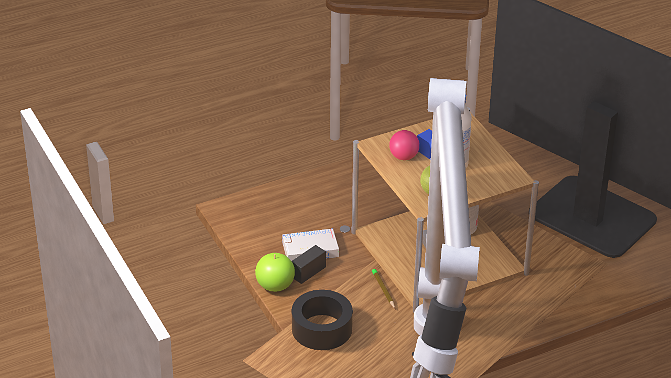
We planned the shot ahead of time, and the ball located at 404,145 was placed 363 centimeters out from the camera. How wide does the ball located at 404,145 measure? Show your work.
Distance ≈ 363.0 cm, as given
Edges: (389, 145), (419, 145)
Apparent size = 419 − 389 = 30 px
Focal length ≈ 1710 px
Physical size = distance × apparent size ÷ focal length = 363.0 × 30 ÷ 1710 = 6.4 cm
